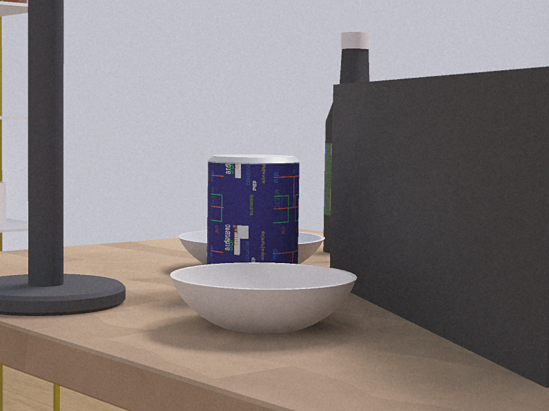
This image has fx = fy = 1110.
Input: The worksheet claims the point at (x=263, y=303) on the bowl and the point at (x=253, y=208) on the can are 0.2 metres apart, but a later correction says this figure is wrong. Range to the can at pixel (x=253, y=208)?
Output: 0.856 metres
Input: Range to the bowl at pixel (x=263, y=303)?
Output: 0.69 metres
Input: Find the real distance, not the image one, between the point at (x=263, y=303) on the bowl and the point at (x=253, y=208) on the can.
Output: 0.176 metres
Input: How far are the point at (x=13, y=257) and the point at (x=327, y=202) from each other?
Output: 0.326 metres
